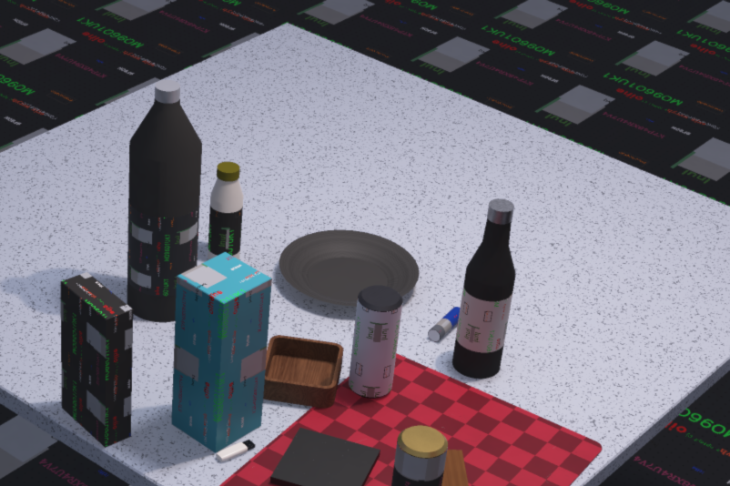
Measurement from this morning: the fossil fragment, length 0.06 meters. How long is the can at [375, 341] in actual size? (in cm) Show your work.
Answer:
Depth: about 206.6 cm
Edges: (367, 398), (382, 286)
Apparent size = sqrt((382 - 367)^2 + (398 - 286)^2) = 113 px
Focal length: about 1740 px
True size = depth * apparent size / focal length = 206.6 * 113 / 1740 = 13.4 cm
